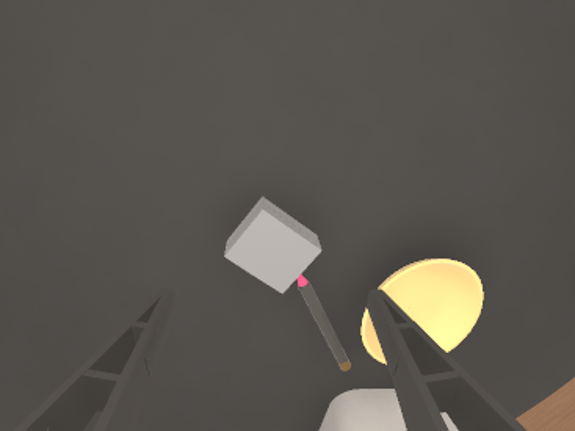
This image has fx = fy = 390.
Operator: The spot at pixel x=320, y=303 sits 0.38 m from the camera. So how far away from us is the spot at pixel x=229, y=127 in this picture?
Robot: ~0.31 m
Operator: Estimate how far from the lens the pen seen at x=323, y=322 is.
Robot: ~0.375 m
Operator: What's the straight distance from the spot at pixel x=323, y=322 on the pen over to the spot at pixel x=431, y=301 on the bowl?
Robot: ~0.118 m
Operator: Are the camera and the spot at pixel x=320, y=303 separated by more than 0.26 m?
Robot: Yes
